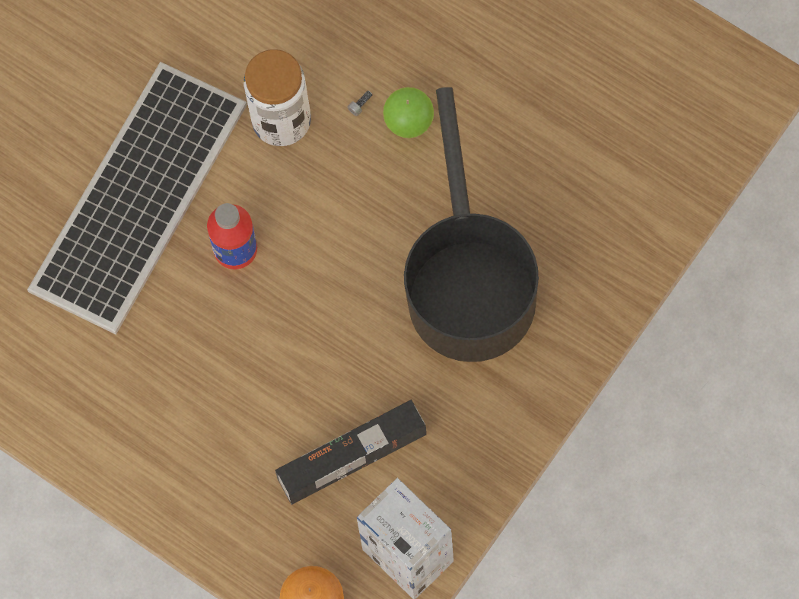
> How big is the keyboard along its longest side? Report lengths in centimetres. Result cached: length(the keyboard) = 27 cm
The true length of the keyboard, not its pixel size, is 27 centimetres.
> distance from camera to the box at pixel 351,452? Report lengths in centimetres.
The depth of the box at pixel 351,452 is 286 centimetres.
